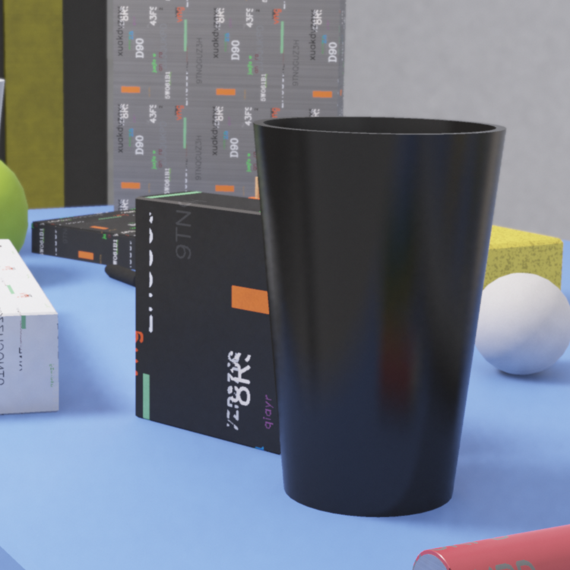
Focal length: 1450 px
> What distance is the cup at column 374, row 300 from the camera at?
16 in
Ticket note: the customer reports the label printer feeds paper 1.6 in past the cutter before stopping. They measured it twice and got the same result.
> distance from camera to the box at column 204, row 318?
20 in
